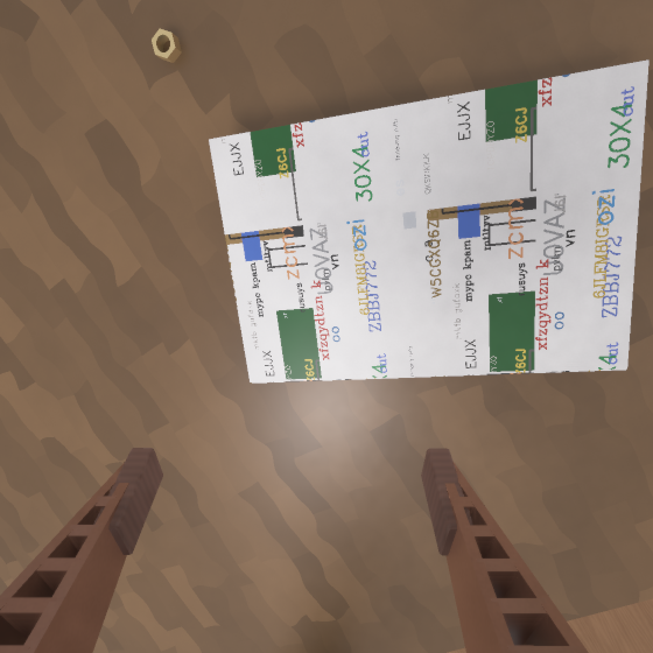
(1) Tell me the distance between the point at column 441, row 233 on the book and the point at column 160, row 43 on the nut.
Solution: ~7.4 in
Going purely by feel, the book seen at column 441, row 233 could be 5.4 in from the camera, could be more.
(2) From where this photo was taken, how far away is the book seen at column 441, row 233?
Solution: ~7.6 in
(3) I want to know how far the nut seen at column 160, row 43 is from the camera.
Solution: ~8.6 in
